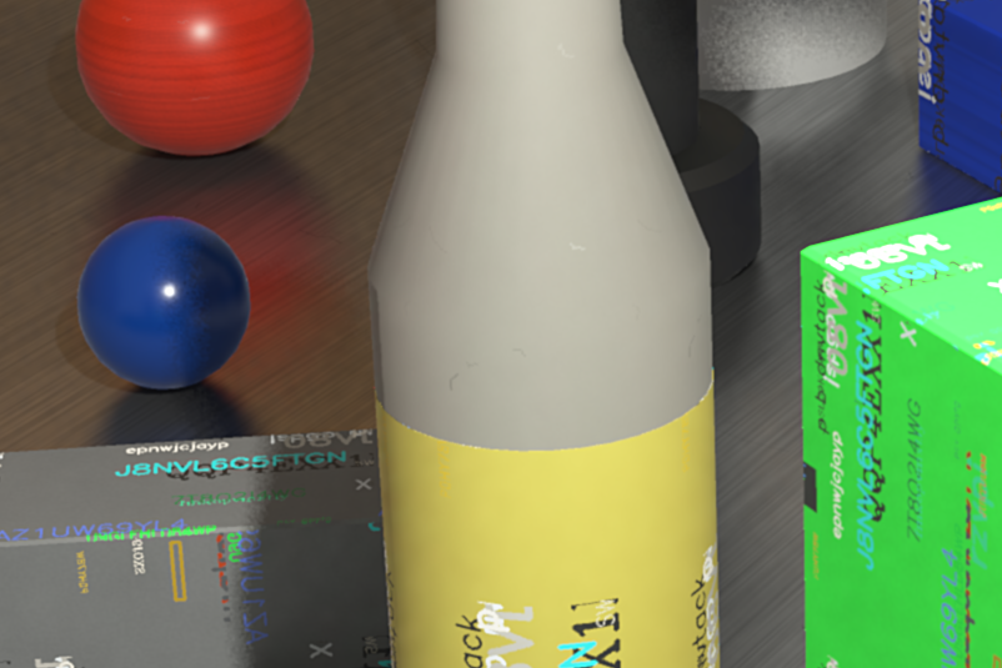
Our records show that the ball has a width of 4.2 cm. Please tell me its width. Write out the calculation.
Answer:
Real size ≈ 4.2 cm (as stated)
No estimate is needed, so the answer is 4.2 cm.
